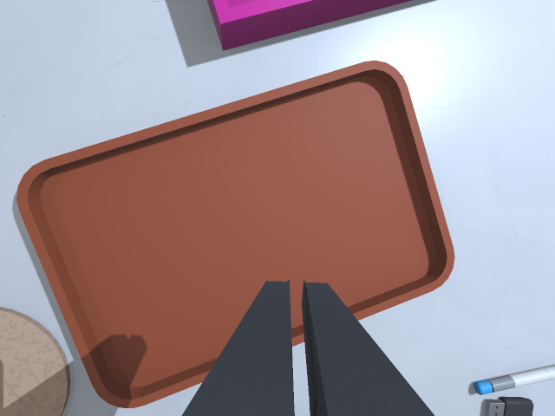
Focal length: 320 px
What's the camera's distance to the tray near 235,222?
0.208 m

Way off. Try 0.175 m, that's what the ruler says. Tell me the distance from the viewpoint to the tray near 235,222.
0.175 m

